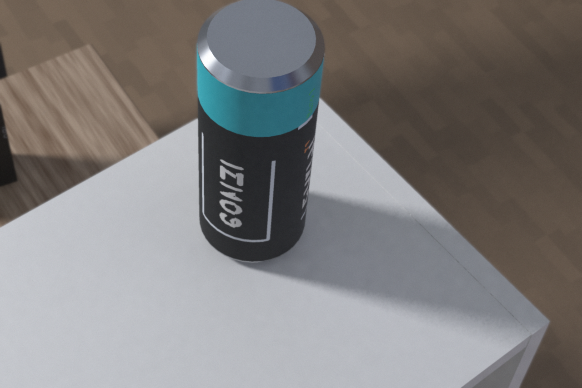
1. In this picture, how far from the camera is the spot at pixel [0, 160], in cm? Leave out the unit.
103.4
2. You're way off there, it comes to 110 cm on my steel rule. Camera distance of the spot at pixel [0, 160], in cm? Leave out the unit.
110
